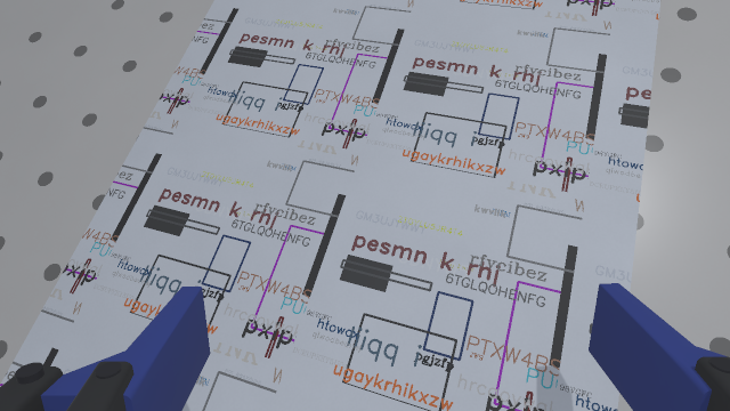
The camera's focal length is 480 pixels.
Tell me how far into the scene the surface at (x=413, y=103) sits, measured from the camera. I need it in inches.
8.2 inches

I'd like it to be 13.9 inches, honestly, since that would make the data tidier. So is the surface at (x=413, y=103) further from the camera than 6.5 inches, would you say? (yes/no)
Yes

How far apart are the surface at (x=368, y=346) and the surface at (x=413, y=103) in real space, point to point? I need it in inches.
4 inches

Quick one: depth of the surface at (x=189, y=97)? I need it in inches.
9 inches

